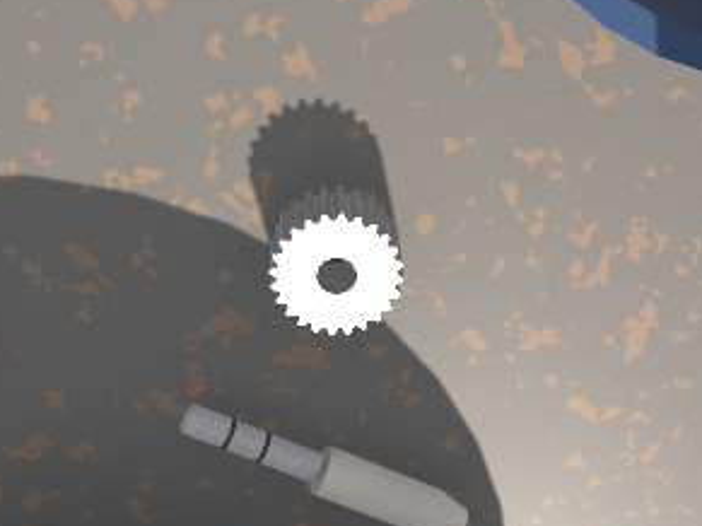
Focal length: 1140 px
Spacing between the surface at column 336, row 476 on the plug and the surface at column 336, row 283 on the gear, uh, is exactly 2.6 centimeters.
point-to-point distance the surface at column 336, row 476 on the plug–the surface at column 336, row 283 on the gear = 2.6 centimeters.
